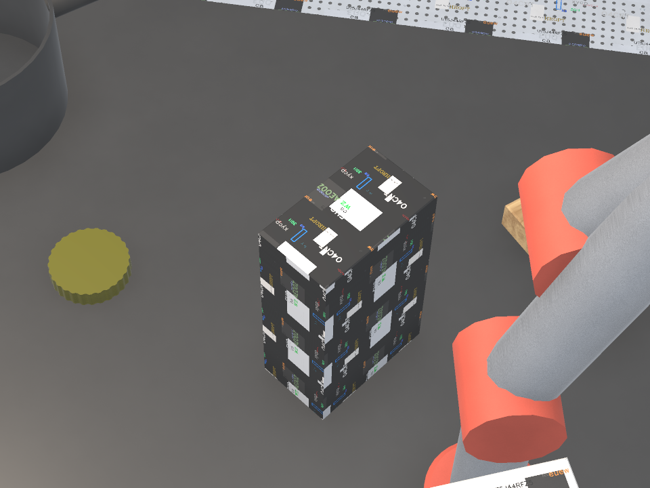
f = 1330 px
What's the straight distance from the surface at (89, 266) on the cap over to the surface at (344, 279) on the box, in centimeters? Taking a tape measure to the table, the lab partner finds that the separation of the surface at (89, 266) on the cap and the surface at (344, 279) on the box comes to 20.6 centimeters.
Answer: 20.6 centimeters
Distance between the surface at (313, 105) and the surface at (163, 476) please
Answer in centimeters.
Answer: 27.9 centimeters
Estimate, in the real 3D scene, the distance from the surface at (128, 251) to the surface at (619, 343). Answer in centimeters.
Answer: 29.5 centimeters
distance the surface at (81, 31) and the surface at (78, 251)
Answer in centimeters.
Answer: 19.3 centimeters
